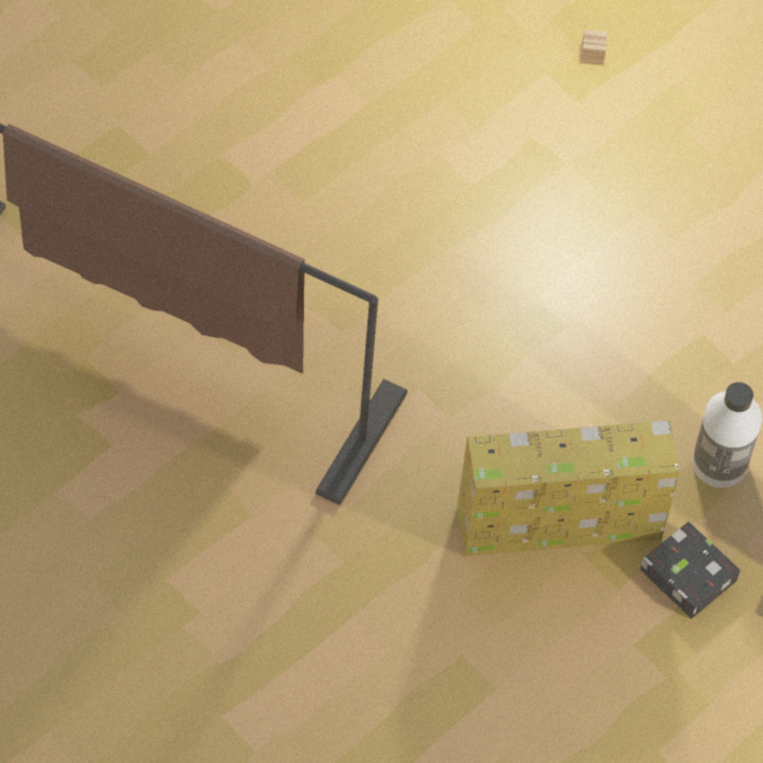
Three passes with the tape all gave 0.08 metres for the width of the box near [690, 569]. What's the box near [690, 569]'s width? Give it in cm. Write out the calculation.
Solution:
Actual size = 8.0 cm, as given
So the width is 8.0 cm.
